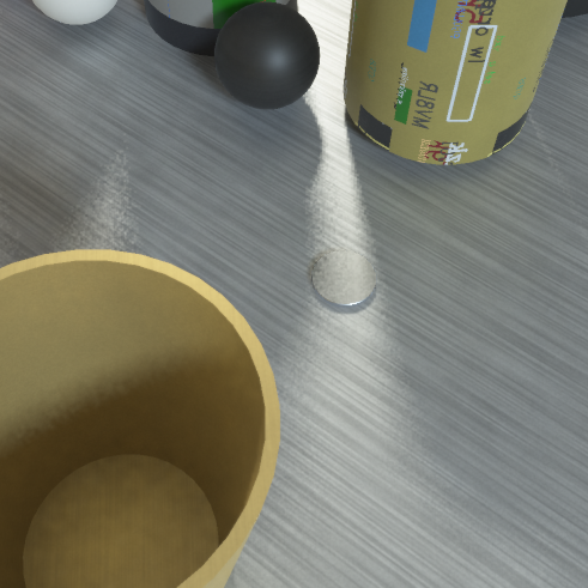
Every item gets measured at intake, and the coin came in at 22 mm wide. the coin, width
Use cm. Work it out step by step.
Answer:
Physical span = 2.2 cm (from the question)
Answer: 2.2 cm
